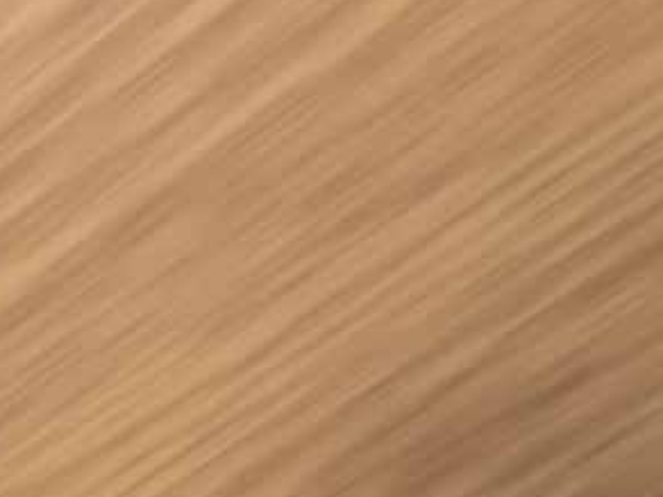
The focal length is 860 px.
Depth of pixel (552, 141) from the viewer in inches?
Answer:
Pixel (552, 141) sits about 6.6 in away.
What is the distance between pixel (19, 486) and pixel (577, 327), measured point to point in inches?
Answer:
Close to 4.7 in.
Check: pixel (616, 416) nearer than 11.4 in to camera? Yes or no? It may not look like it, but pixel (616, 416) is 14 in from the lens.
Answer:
no
